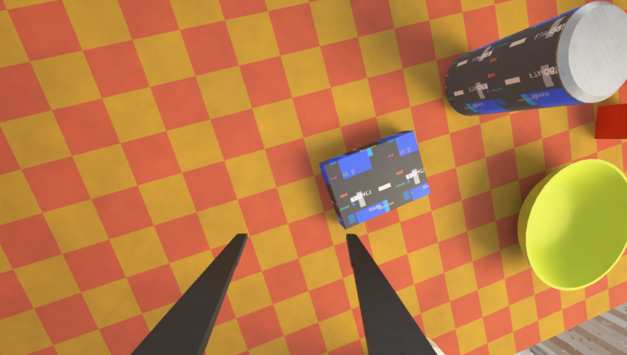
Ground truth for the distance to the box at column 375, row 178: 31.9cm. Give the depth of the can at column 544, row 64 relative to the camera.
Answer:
The camera is 22.3cm from the can at column 544, row 64.
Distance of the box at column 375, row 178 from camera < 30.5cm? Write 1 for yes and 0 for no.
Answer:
0
